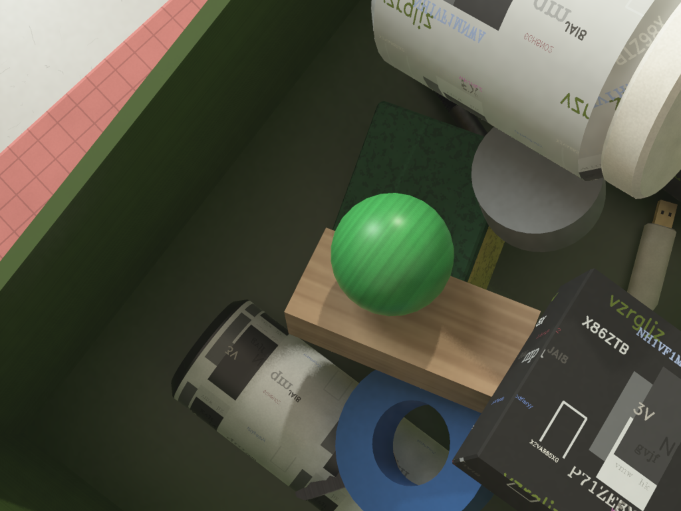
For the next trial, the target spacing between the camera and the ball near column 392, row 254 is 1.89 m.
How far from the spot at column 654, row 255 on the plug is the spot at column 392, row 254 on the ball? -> about 0.187 m
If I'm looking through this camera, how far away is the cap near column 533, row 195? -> about 0.416 m
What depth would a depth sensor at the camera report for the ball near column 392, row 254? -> about 0.37 m
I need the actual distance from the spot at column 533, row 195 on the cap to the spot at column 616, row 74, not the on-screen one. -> about 0.084 m
